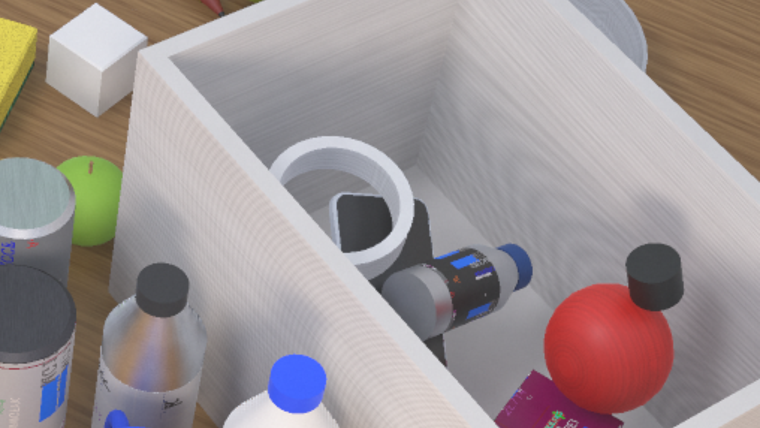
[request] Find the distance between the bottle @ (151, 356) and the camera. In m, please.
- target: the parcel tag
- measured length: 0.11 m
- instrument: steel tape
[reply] 1.35 m
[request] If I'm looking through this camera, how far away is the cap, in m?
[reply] 1.36 m
